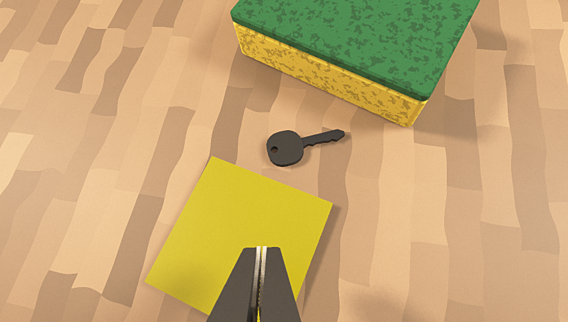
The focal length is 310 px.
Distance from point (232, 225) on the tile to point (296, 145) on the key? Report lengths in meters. 0.053 metres
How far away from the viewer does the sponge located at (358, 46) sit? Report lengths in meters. 0.15 metres
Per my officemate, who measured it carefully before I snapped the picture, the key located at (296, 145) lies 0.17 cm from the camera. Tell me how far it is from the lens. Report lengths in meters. I think there's been a mix-up: it looks like 0.166 metres, not 0.17 cm.
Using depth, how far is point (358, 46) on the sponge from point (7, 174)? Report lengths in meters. 0.205 metres
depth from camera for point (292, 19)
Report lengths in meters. 0.16 metres
